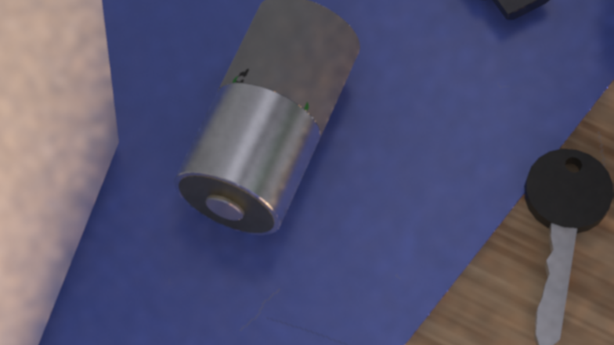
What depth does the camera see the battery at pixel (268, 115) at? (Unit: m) 0.374 m
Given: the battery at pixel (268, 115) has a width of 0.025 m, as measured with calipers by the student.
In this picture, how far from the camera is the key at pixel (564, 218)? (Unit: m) 0.384 m
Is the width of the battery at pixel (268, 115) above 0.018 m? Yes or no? yes
